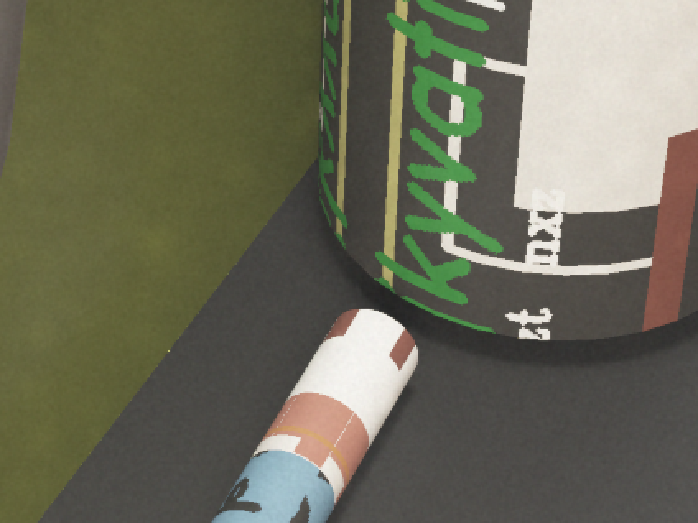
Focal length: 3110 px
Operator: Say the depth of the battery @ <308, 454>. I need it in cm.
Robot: It's about 45.5 cm away.
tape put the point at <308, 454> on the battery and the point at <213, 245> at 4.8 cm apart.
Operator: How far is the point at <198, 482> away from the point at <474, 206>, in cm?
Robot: Straight line: 5.6 cm.
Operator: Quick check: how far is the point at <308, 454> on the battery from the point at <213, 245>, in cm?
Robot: 4.8 cm, as you mentioned.
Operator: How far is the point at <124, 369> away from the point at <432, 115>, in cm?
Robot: It comes to 5.8 cm.
